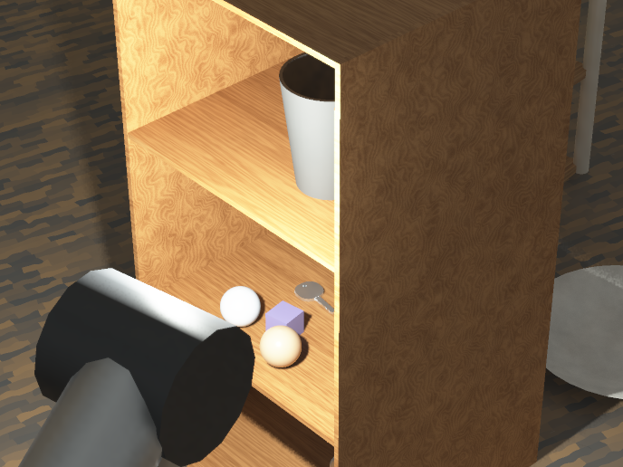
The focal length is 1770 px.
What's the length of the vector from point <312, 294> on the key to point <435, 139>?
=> 0.33 meters
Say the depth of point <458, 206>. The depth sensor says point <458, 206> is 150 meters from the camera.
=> It looks closer to 1.55 meters, so I'd double-check that 150 meters.
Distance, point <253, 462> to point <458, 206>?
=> 0.45 meters
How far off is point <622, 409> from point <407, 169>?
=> 0.58 meters
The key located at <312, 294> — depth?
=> 1.76 meters
